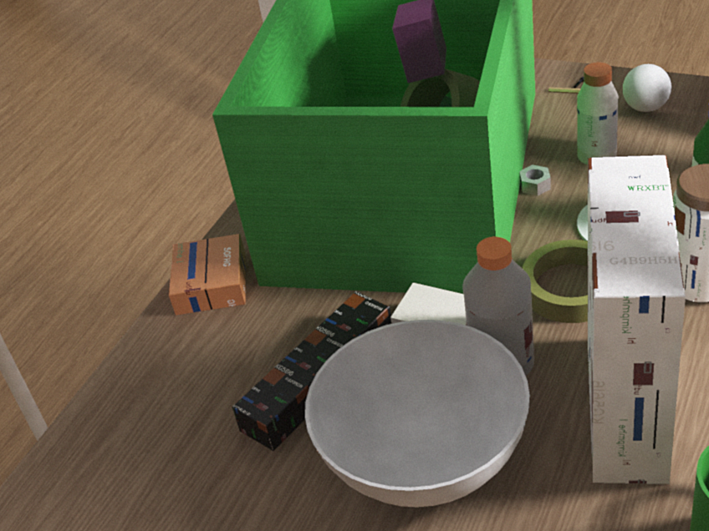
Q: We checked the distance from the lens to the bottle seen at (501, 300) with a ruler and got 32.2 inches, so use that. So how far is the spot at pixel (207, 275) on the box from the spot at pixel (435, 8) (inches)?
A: 14.1 inches
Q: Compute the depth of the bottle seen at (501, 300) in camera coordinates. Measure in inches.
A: 32.2 inches
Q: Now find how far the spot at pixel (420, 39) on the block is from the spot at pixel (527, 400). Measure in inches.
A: 16 inches
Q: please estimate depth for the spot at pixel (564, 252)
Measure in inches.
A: 38 inches
